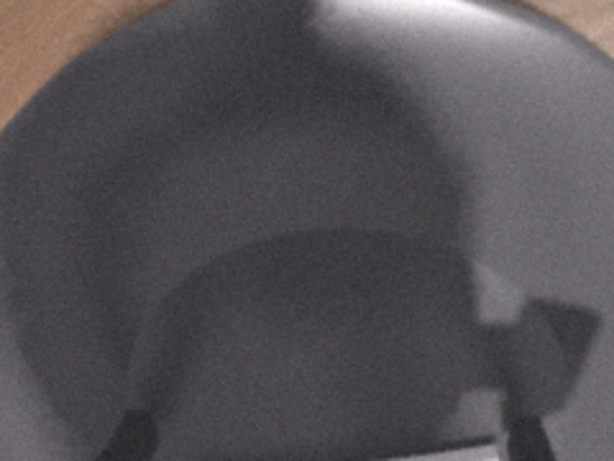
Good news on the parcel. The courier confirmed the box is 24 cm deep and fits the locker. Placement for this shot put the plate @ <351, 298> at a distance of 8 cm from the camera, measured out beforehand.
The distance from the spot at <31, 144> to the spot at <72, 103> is 1 cm.
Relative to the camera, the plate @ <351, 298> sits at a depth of 8 cm.
